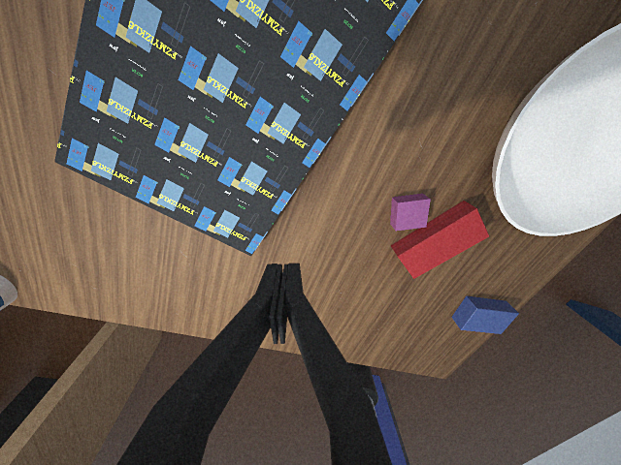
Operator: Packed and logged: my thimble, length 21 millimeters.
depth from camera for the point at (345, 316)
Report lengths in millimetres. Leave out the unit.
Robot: 328
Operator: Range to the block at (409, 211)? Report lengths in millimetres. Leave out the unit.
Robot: 237
